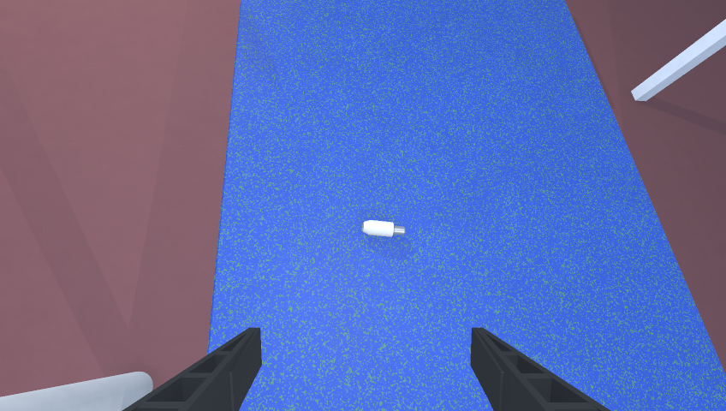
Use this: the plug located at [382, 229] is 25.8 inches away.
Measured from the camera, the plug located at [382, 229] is 25.8 inches away.
